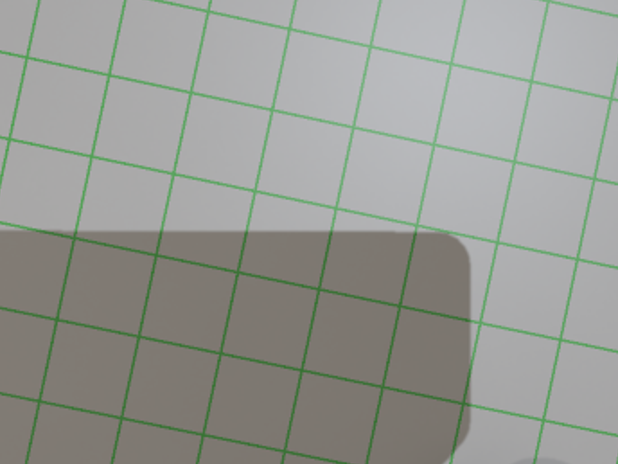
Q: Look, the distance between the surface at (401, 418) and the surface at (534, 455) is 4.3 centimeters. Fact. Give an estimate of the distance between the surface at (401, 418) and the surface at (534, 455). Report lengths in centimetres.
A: 4.3 centimeters
